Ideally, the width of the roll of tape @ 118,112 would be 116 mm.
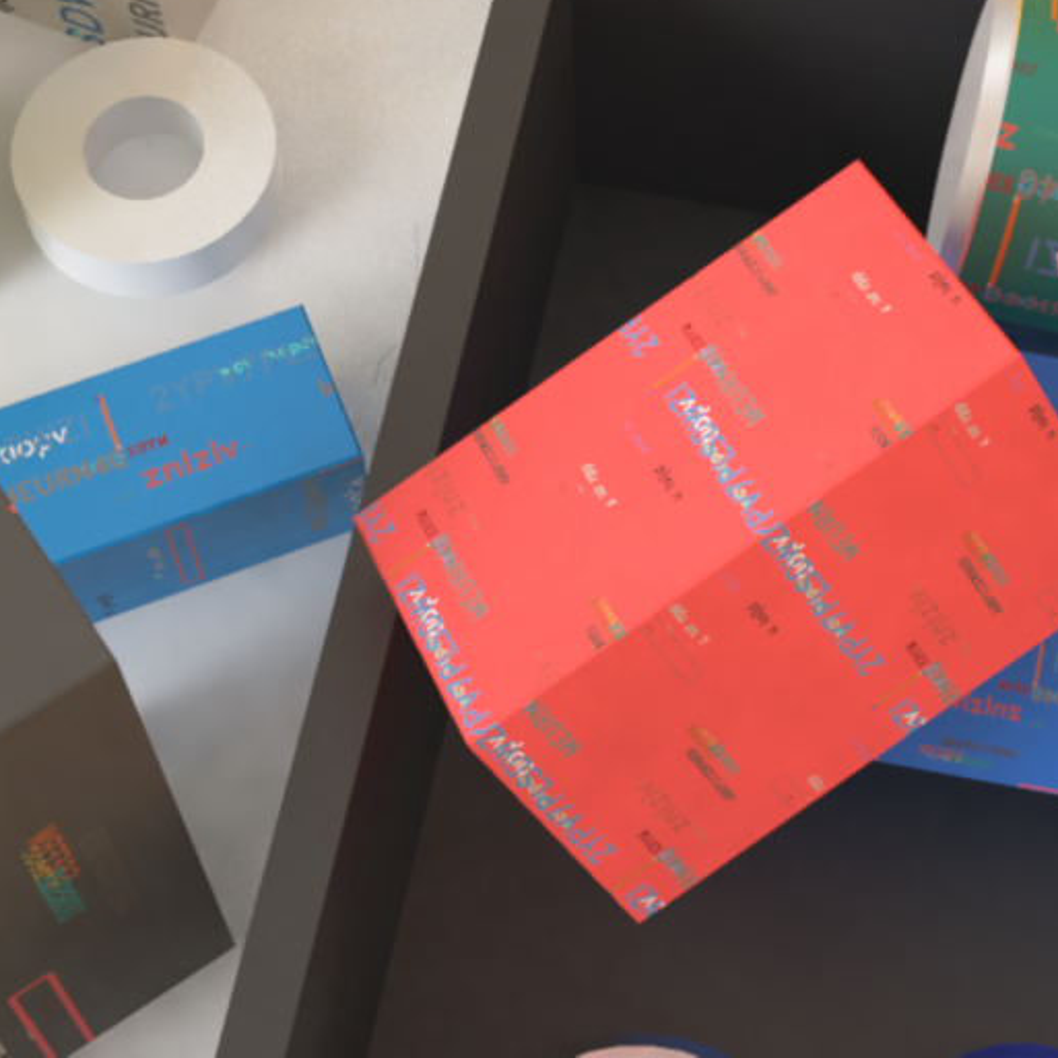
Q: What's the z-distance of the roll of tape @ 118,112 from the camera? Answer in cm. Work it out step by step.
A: Real size ≈ 6.8 cm
Opposite edges: (22, 209), (273, 125)
Size in the image = √((273 - 22)² + (209 - 125)²) = 265 px
Focal length ≈ 2950 px
Depth = focal length · real size / size in the image = 2950 · 6.8 / 265 = 75.7 cm
